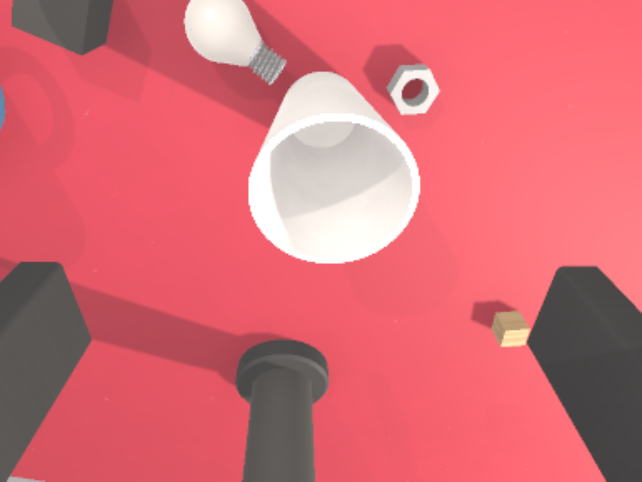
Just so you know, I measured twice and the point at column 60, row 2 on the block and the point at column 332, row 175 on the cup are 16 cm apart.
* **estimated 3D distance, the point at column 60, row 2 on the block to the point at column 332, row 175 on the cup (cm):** 16
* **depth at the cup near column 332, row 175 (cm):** 24
